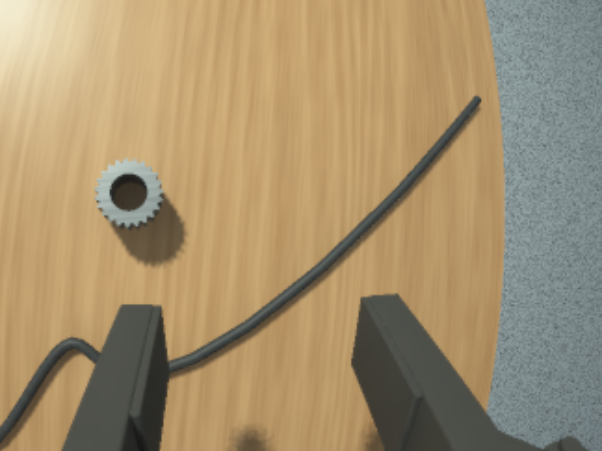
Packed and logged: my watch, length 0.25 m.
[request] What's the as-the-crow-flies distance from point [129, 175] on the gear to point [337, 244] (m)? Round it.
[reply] A string stretched from point [129, 175] on the gear to point [337, 244] would measure 0.11 m.
